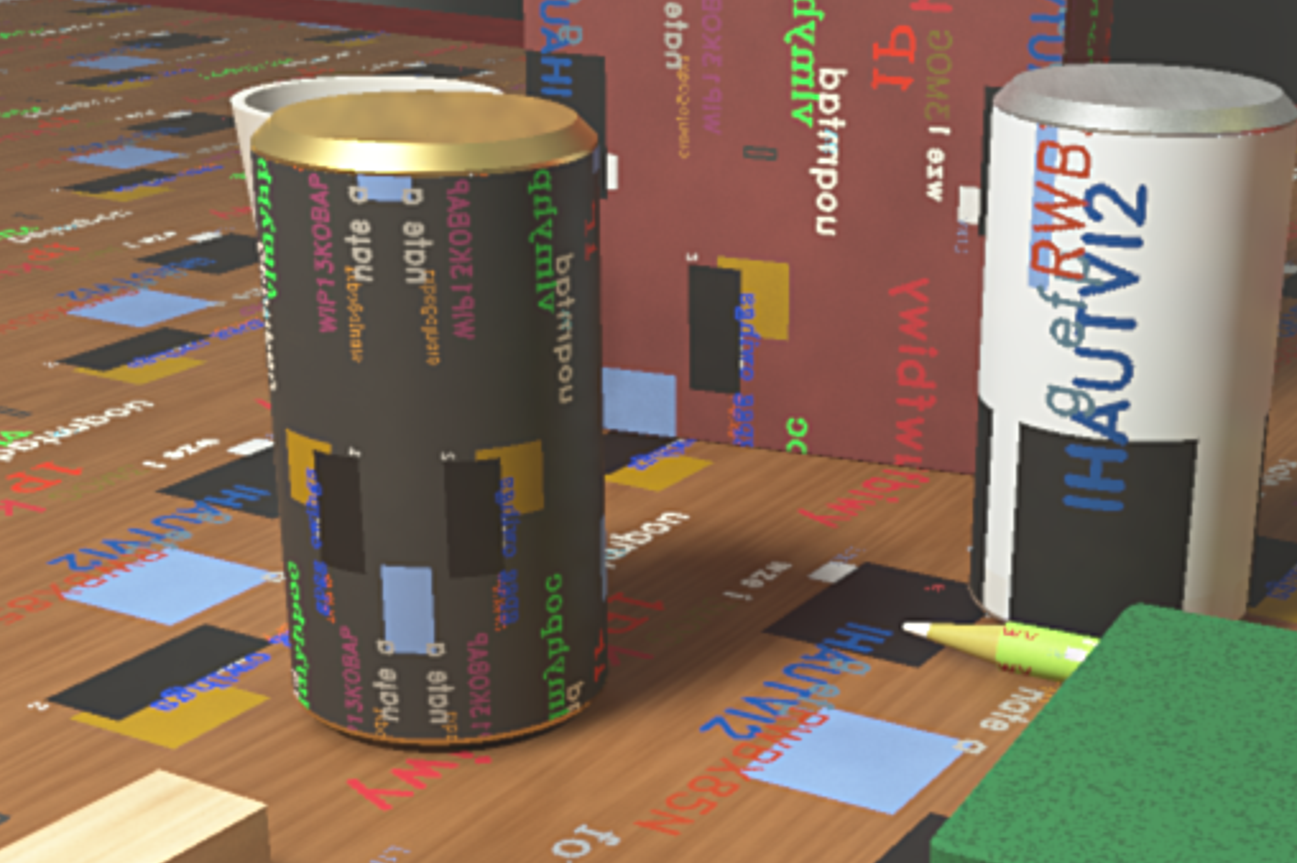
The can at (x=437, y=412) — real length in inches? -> 5.1
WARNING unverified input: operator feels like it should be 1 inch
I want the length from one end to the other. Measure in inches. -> 5.1
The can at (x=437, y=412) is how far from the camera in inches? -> 16.8
